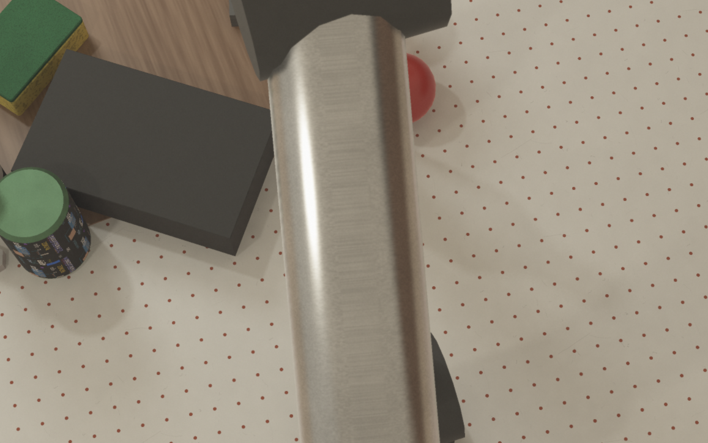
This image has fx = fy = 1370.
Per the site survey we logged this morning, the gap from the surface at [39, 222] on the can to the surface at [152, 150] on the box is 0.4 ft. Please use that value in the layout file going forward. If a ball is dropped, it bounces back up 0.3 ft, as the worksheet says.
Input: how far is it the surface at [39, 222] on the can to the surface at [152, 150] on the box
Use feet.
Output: 0.4 ft.
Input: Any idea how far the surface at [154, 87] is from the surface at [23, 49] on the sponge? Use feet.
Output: 0.4 ft.
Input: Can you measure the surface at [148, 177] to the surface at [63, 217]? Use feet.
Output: 0.3 ft.
